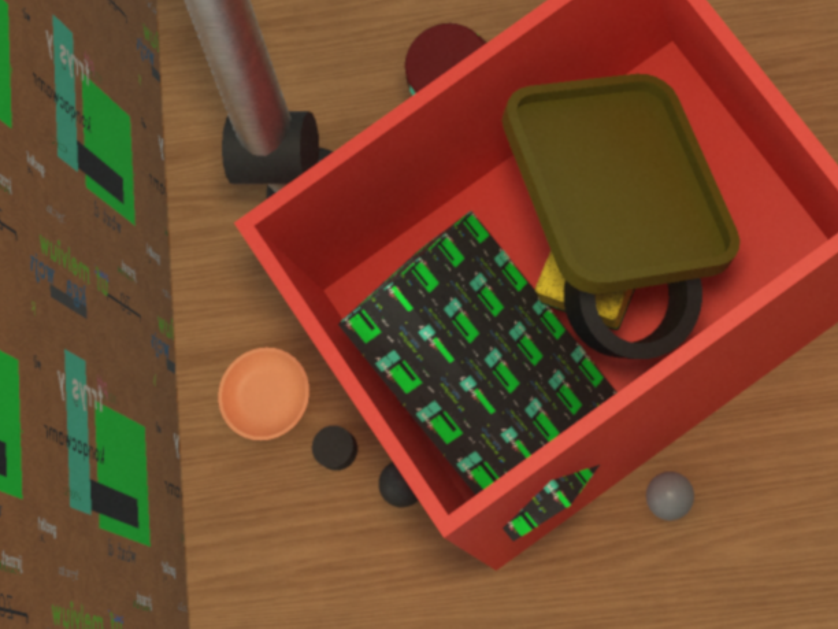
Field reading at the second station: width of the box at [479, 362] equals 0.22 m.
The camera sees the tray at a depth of 2.13 m.
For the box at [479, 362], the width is 0.22 m.
